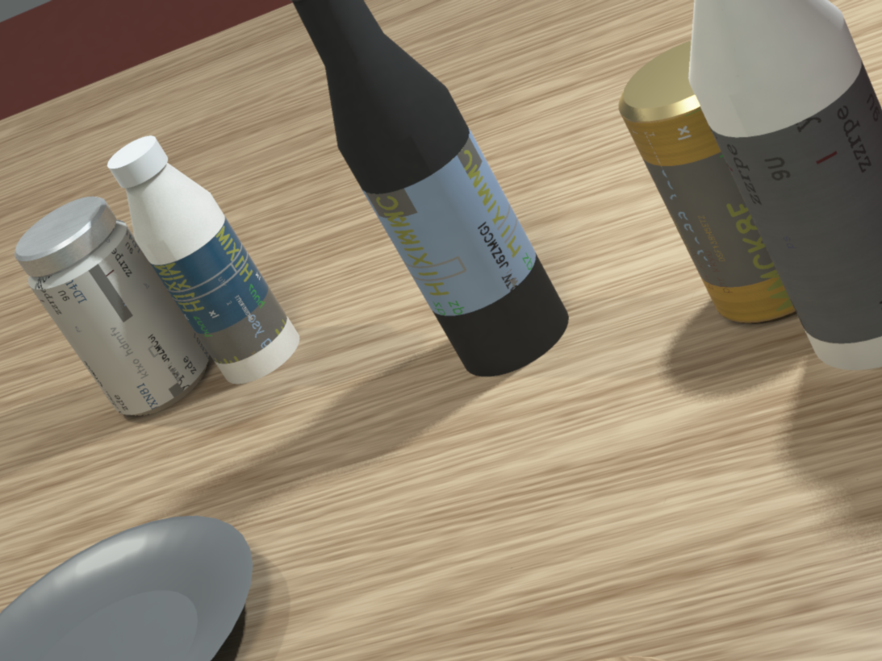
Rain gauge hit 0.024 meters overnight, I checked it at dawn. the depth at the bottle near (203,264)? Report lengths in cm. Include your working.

Physical size ≈ 4.8 cm
Opposite edges: (162, 281), (236, 235)
Apparent size = √((236 - 162)² + (281 - 235)²) = 87 px
Focal length ≈ 1940 px
Distance = focal length × physical size / apparent size = 1940 × 4.8 / 87 = 107.0 cm
